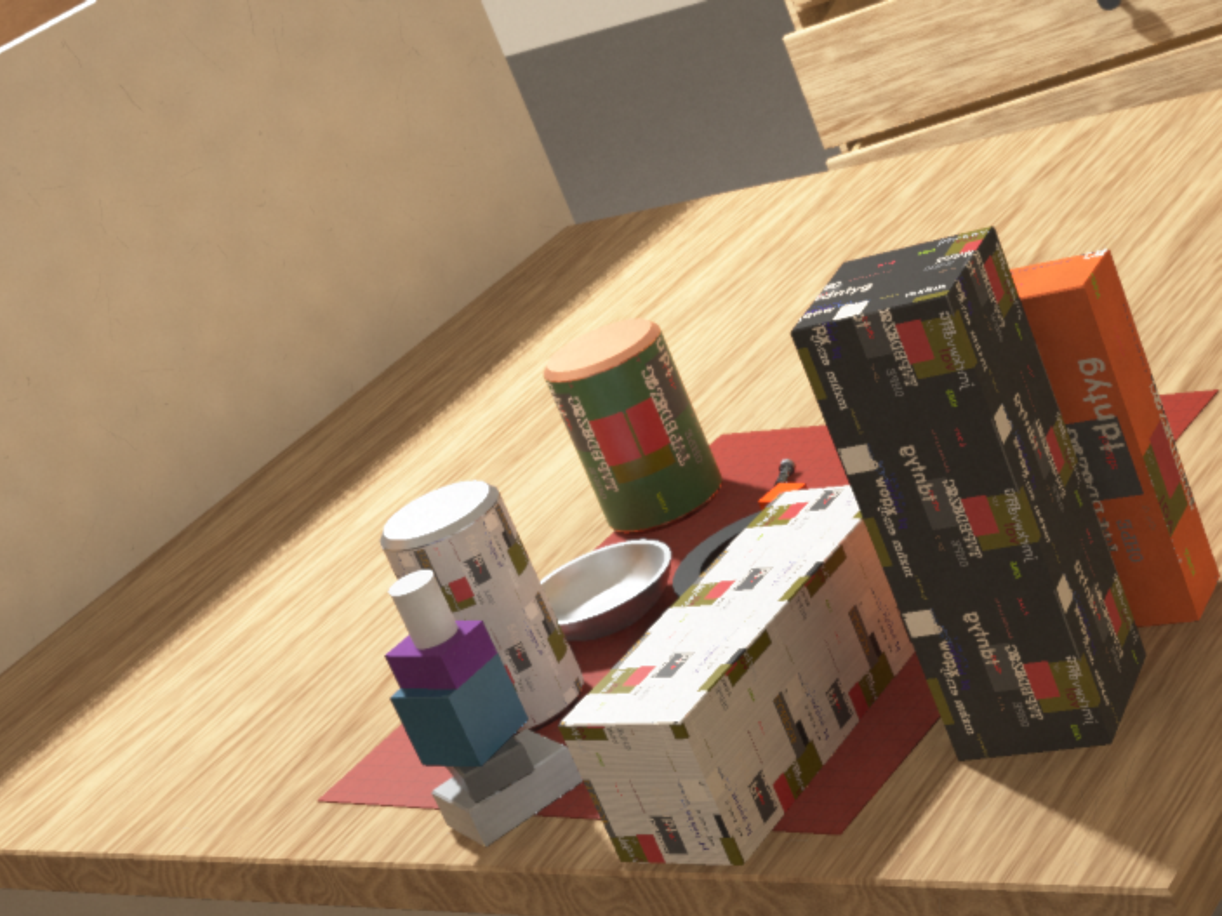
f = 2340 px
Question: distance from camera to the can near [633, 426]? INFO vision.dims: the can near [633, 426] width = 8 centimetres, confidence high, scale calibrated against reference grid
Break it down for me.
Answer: Physical span = 8.0 cm (from the question)
Opposite edges: (577, 451), (691, 402)
Apparent span = √((691 - 577)² + (451 - 402)²) = 124 px
Distance from the camera = focal length × physical span / apparent span = 2340 × 8.0 / 124 = 151.0 cm
